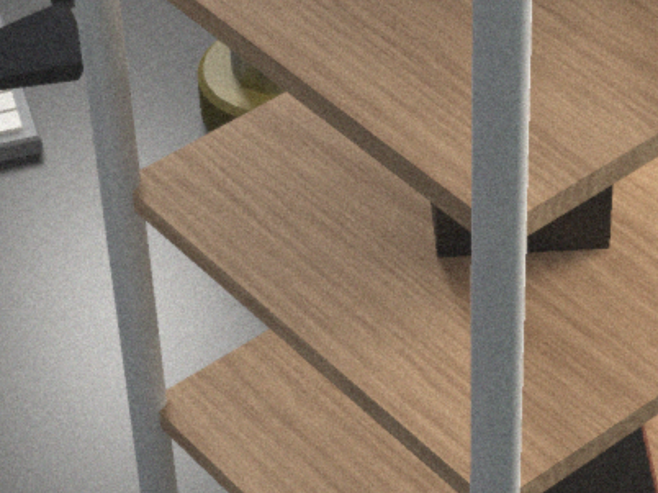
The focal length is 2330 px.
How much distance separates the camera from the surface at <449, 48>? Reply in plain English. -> It's roughly 80.1 cm from the lens.
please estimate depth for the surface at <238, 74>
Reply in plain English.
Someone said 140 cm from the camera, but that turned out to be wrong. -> Estimated at 137.6 cm.
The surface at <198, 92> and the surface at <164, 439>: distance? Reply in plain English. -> Looks like 38.6 cm.
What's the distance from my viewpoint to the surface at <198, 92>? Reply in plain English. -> I'd estimate 139.6 cm.
